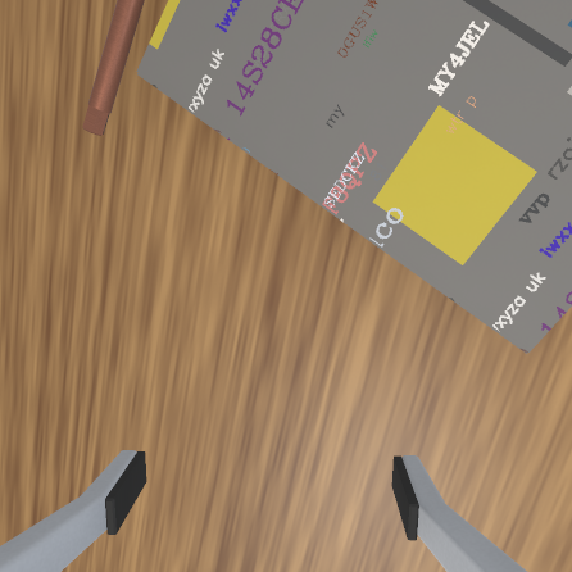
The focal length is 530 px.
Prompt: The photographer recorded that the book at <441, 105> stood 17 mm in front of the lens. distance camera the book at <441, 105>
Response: It looks closer to 17.1 centimeters, so I'd double-check that 17 mm.

